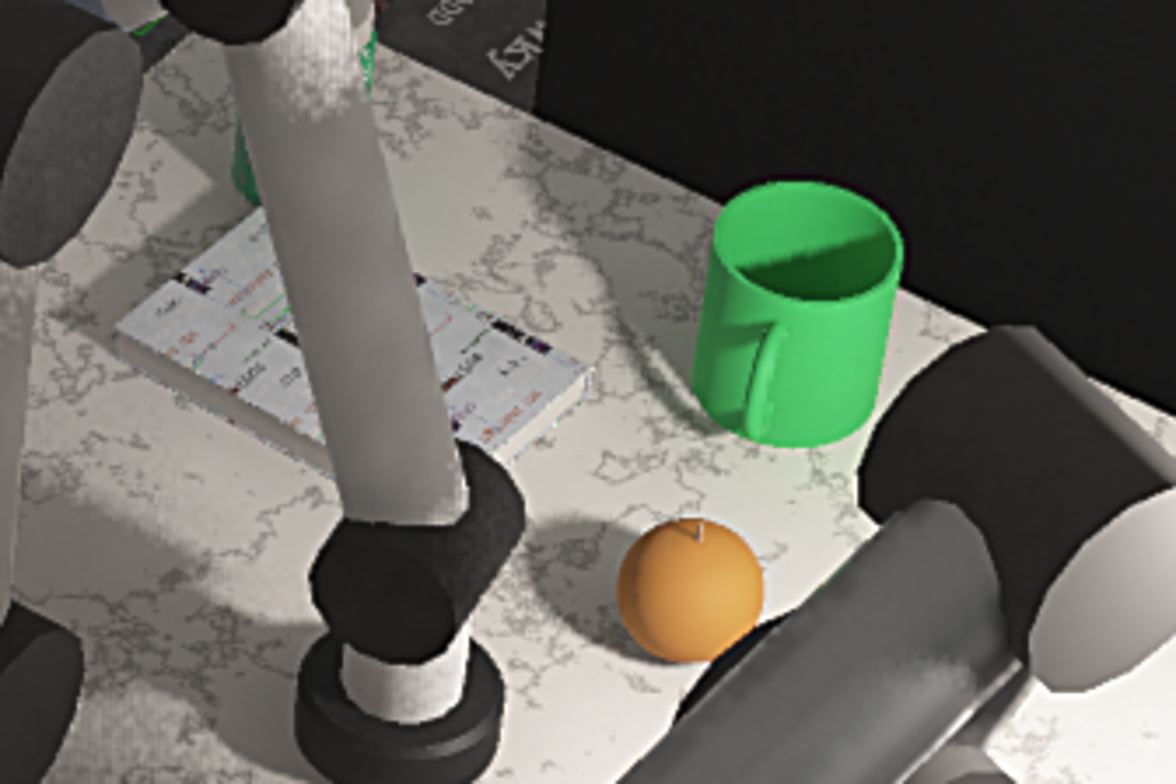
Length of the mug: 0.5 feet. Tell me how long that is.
0.5 feet

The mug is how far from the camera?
12.6 feet

